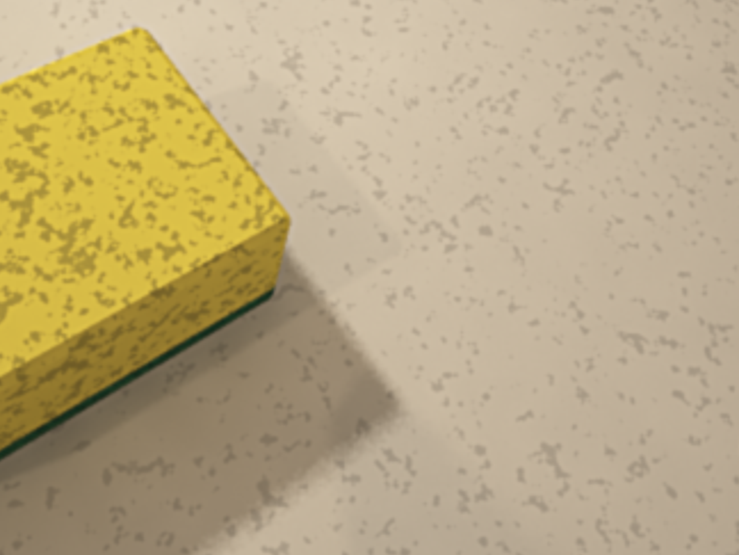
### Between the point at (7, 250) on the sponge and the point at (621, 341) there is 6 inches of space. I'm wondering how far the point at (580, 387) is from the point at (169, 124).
Straight line: 5 inches.

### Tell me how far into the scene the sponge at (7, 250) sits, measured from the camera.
The camera is 7 inches from the sponge at (7, 250).

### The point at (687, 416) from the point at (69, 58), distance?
It comes to 7 inches.

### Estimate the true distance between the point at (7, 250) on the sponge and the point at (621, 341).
6 inches

